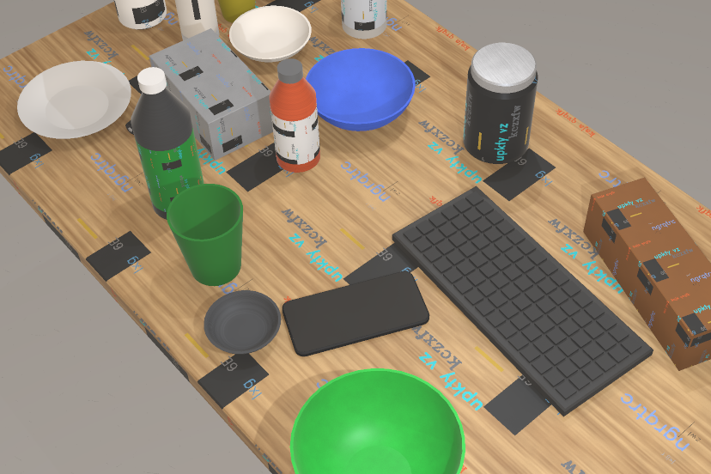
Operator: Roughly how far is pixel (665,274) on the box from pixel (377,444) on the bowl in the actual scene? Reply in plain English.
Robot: approx 0.361 meters
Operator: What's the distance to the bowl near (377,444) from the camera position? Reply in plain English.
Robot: It's roughly 1.116 meters from the lens.
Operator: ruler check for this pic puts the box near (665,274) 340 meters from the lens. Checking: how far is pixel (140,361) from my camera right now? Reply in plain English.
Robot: Close to 1.954 meters.
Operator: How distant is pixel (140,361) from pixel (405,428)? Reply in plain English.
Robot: Estimated: 0.949 meters.
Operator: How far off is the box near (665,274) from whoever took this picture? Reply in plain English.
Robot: 340 meters can't be right. It looks like about 1.166 meters.
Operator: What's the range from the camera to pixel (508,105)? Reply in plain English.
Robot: About 1.283 meters from the camera.
